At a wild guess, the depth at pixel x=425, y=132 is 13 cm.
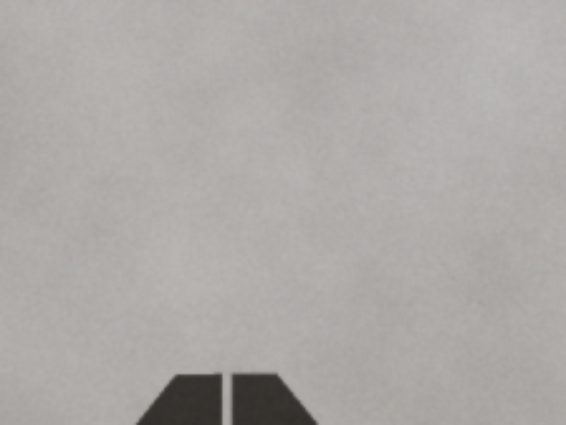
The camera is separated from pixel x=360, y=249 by 17 cm.
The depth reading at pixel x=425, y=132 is 18 cm.
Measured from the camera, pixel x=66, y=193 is 16 cm away.
